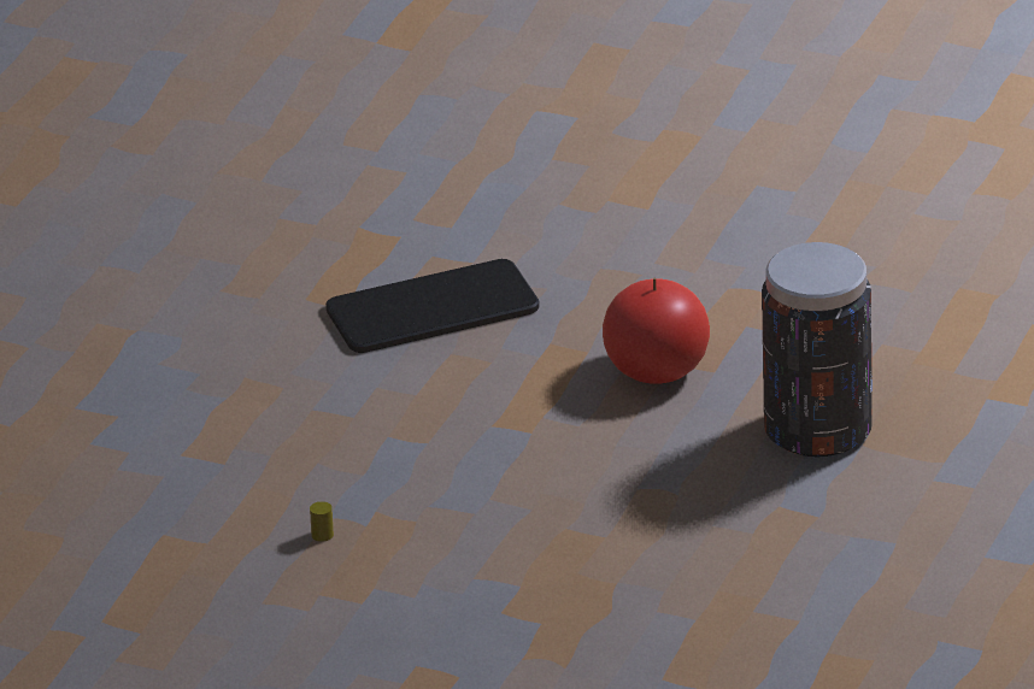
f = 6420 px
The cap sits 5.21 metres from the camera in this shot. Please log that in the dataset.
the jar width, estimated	0.09 metres
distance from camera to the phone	5.5 metres
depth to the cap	5.21 metres
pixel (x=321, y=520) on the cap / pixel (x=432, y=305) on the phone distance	0.34 metres
